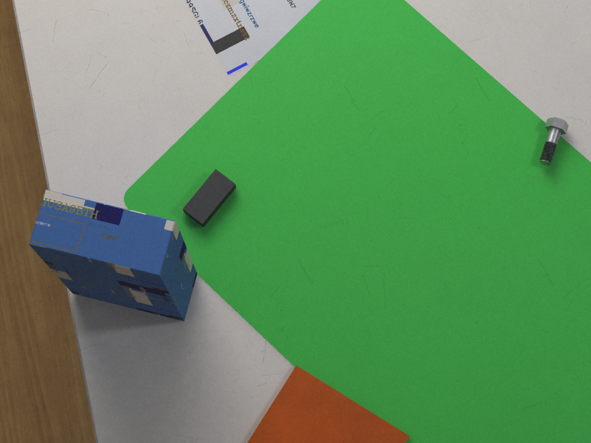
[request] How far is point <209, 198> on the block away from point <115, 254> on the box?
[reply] 187 mm
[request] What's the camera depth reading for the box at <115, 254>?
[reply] 908 mm
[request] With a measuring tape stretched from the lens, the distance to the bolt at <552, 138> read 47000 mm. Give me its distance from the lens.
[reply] It looks closer to 1089 mm, so I'd double-check that 47000 mm.
